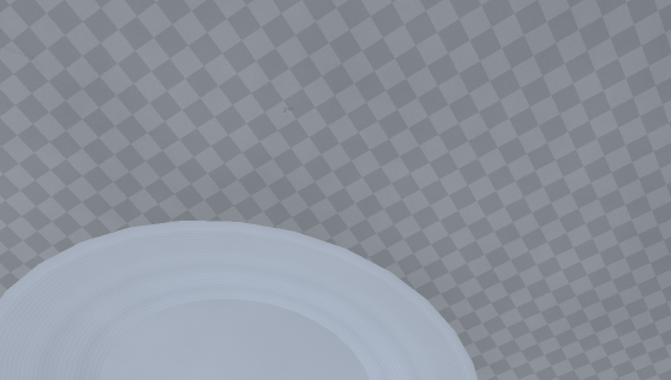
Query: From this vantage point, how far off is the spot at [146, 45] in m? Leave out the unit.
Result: 0.206
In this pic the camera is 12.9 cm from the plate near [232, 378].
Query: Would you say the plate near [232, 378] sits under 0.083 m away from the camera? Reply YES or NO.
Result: NO
